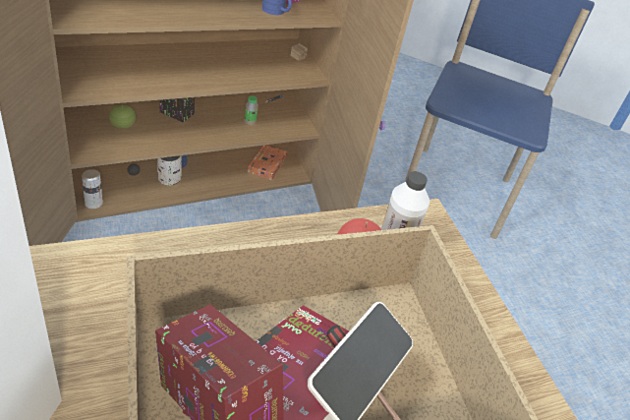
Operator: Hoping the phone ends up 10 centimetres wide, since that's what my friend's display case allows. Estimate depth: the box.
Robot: ~52.8 centimetres
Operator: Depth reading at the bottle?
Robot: ~86.4 centimetres
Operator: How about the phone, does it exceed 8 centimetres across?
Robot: no
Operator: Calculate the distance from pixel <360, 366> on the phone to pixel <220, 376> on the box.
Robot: ~17.2 centimetres
